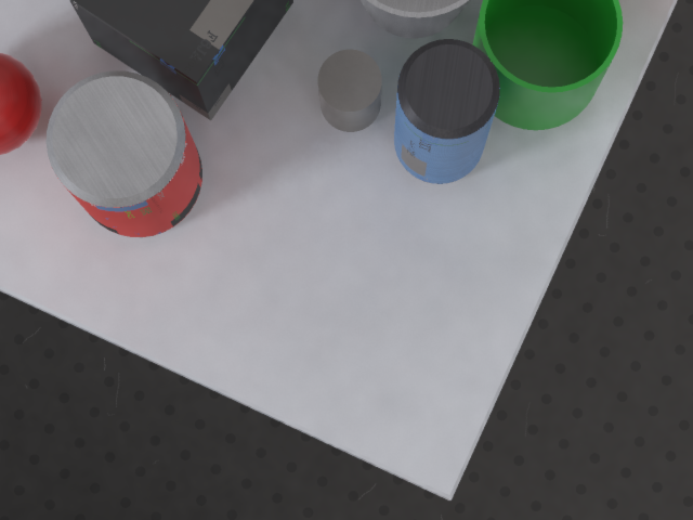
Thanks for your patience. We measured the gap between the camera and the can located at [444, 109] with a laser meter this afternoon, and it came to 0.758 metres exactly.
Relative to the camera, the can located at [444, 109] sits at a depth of 0.758 metres.
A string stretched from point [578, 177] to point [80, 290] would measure 0.241 metres.
